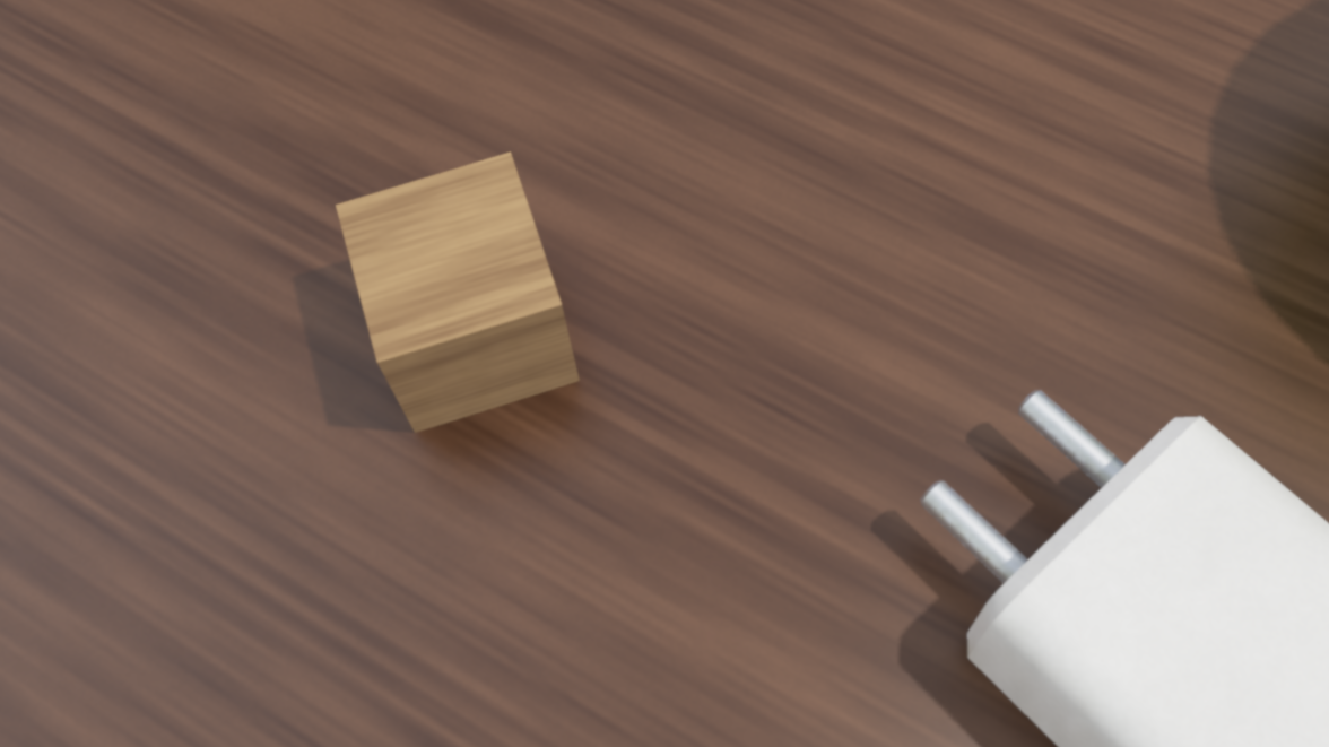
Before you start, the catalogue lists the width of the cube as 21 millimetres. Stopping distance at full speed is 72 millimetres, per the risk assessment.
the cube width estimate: 21 millimetres
